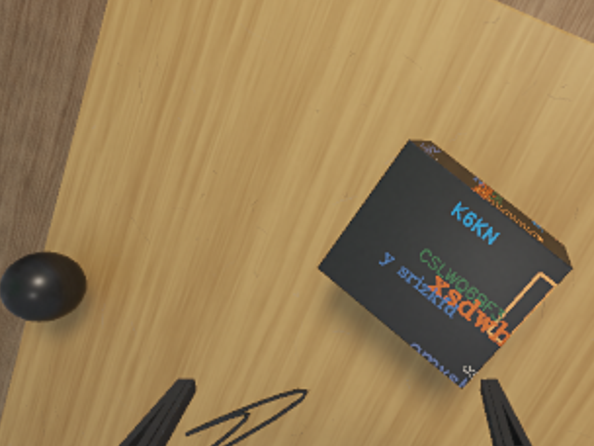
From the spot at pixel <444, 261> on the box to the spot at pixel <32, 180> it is 59.3 inches.
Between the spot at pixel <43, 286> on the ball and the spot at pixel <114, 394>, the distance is 4.8 inches.
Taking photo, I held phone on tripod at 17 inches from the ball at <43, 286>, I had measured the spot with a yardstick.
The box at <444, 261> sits 10.3 inches from the camera.
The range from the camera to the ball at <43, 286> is 17 inches.
